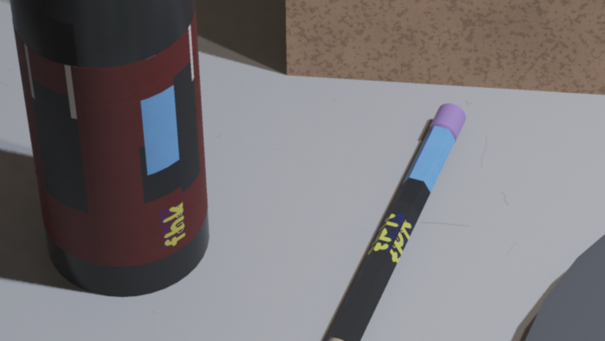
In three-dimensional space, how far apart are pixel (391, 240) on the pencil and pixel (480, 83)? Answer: roughly 0.098m
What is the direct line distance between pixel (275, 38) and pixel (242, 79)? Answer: roughly 0.027m
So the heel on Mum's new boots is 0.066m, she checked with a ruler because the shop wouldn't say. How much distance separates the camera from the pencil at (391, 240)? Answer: roughly 0.619m
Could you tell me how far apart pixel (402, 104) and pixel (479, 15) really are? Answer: roughly 0.046m
